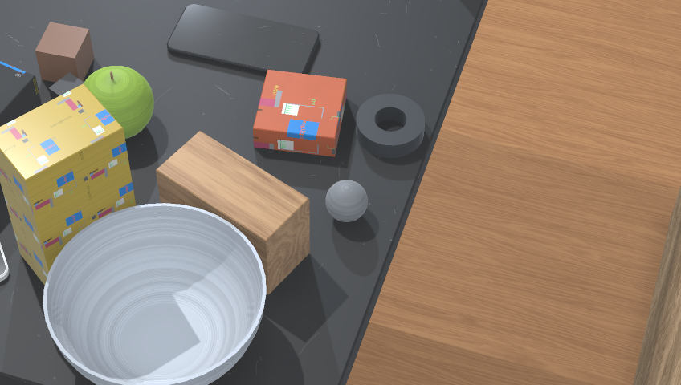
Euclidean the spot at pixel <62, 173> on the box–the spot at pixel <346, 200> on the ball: 27.6 cm.
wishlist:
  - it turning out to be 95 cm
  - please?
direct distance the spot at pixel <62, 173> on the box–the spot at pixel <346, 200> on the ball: 27.6 cm.
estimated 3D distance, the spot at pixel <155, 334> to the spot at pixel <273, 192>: 16.5 cm.
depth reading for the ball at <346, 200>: 132.7 cm.
